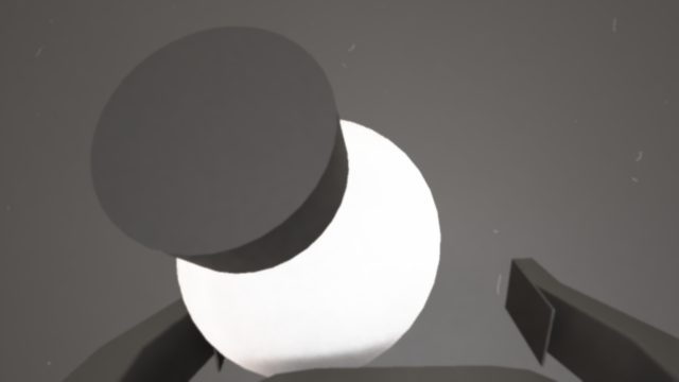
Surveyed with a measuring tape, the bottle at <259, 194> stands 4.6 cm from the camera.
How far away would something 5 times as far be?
That comes to 23 cm.
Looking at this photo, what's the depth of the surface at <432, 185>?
23.1 cm.
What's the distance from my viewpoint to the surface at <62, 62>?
That's 30.2 cm.
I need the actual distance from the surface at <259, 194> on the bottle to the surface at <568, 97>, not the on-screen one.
Straight line: 24.8 cm.
